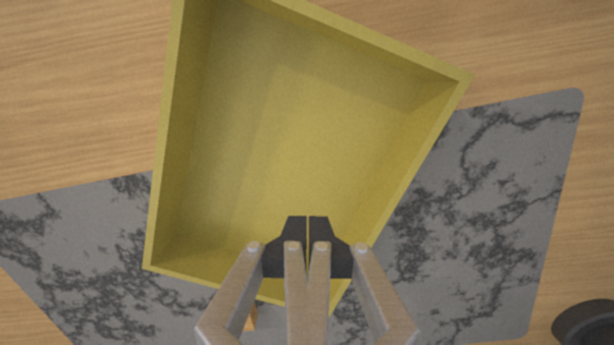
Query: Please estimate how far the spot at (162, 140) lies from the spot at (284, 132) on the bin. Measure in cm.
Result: ~9.9 cm.
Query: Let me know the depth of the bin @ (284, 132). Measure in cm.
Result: ~21.9 cm.
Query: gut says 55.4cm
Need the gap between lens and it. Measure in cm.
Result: ~21.9 cm.
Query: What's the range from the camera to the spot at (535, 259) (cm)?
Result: ~27.6 cm.
